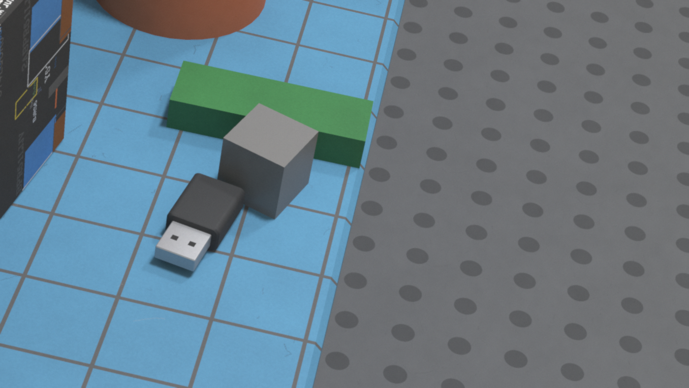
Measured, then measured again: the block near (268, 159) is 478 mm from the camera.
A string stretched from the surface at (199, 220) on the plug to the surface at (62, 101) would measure 56 mm.
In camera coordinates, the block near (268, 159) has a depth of 478 mm.
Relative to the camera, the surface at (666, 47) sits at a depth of 2081 mm.
